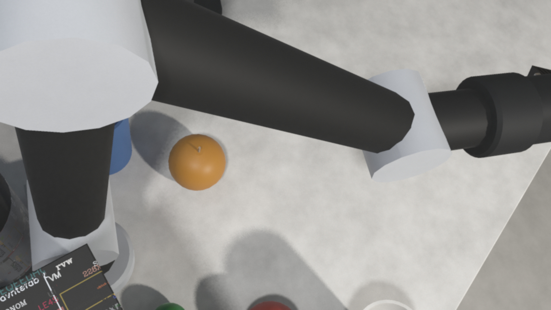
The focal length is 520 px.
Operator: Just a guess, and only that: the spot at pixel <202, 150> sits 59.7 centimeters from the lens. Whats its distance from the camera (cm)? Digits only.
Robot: 57.3
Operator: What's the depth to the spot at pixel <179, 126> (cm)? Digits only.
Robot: 64.7
